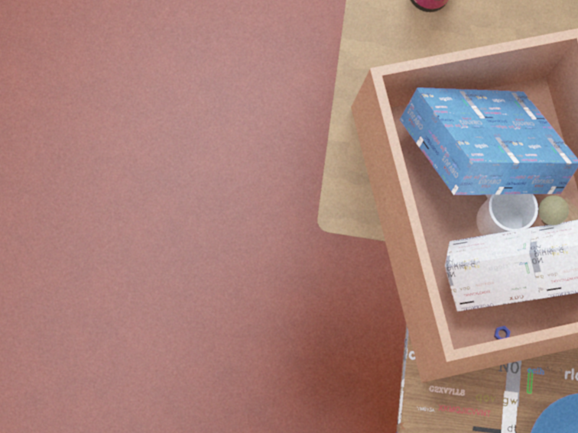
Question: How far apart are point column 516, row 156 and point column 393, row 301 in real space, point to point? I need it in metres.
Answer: 1.03

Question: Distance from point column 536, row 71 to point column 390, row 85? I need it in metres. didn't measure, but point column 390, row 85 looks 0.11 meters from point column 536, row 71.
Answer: 0.24

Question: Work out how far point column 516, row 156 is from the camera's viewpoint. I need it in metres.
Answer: 2.4

